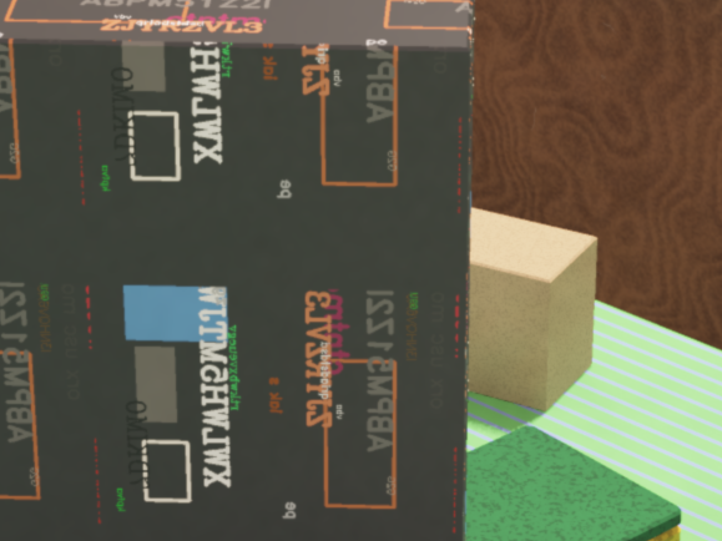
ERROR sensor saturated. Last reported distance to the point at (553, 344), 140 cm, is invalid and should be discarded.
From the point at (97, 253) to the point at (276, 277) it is 4.1 cm.
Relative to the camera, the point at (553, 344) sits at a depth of 107.1 cm.
